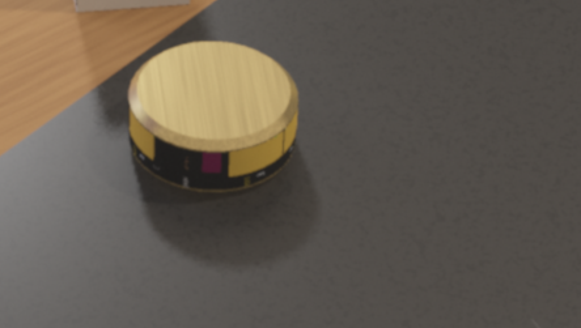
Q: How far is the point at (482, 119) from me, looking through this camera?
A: About 1.28 metres.
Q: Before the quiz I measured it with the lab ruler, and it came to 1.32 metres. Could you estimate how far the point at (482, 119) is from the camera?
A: 1.32 metres.
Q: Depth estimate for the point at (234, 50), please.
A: About 1.3 metres.
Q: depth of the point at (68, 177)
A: About 1.27 metres.
